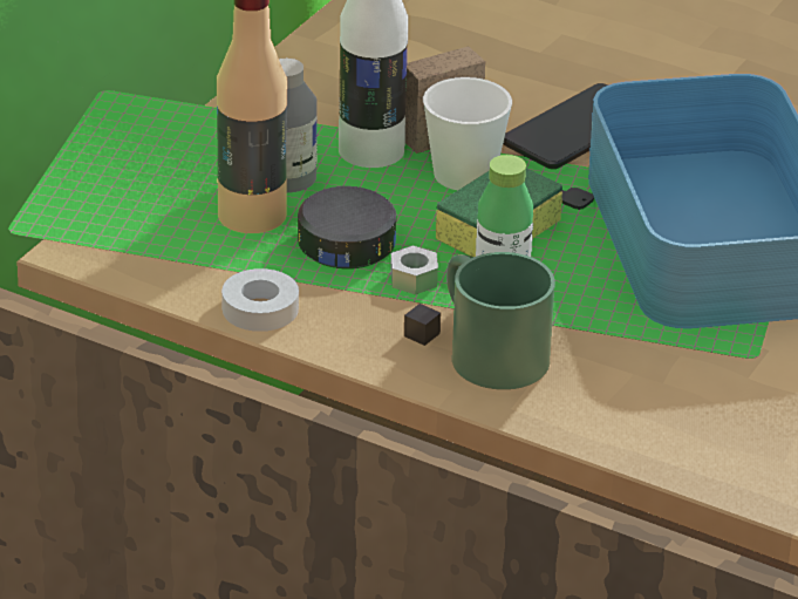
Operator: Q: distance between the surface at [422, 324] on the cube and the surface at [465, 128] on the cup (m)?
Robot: Approx. 0.23m.
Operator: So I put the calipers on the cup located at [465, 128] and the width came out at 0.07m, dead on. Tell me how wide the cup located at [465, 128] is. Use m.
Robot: 0.07m.
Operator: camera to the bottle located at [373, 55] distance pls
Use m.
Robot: Approx. 2.82m.
